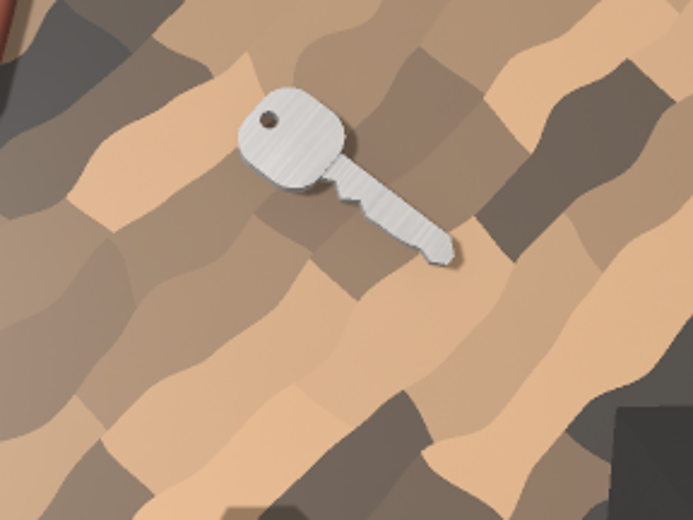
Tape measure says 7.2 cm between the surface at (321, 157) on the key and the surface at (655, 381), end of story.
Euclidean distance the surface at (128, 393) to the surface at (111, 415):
0.5 cm.
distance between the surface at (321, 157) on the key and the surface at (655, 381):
7.2 cm.
